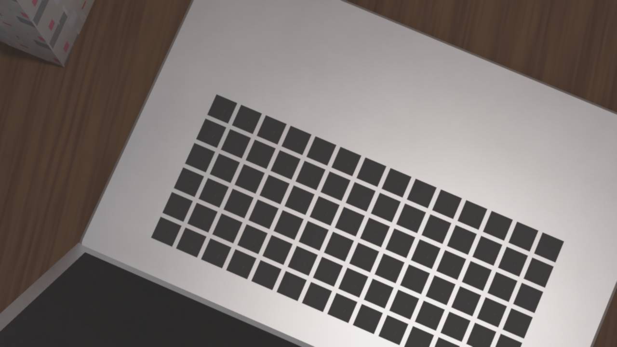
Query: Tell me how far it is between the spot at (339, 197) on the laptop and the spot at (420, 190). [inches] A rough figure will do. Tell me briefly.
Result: The distance is about 2 in.
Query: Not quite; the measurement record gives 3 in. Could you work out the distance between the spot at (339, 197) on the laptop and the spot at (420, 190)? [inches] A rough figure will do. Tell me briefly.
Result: The stated value is 3 in.
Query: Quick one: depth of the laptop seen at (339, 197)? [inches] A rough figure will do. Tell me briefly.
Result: 58 in.
